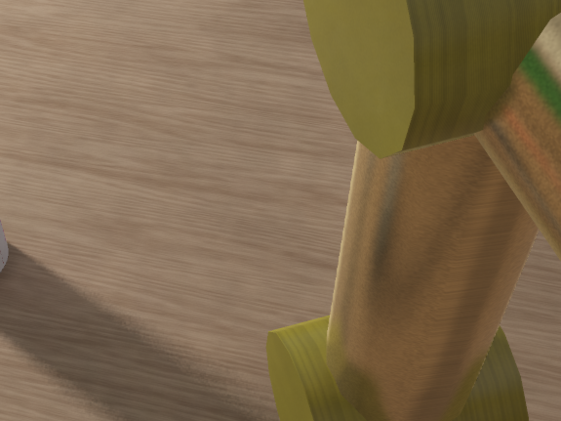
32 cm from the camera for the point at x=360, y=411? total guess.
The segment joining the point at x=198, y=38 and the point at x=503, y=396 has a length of 44 cm.
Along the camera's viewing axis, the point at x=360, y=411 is 48.6 cm out.
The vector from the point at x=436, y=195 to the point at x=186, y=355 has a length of 35 cm.
